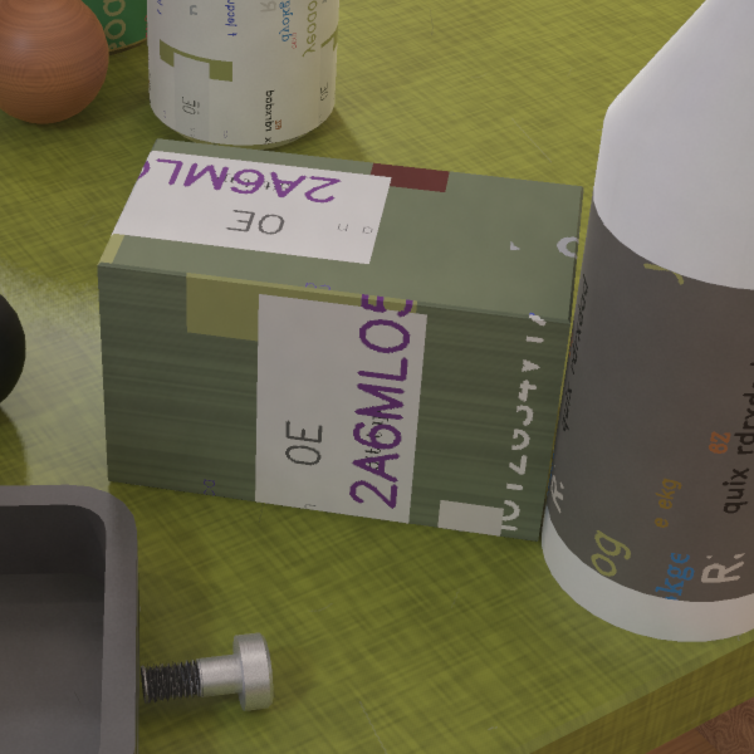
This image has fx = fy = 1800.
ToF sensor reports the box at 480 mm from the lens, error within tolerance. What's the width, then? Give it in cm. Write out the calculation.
Depth ≈ 48.0 cm (as stated)
Edge pixels: (100, 299), (563, 364)
Apparent size = √((563 - 100)² + (364 - 299)²) = 468 px
True size = depth × apparent size / focal length = 48.0 × 468 / 1800 = 12.5 cm
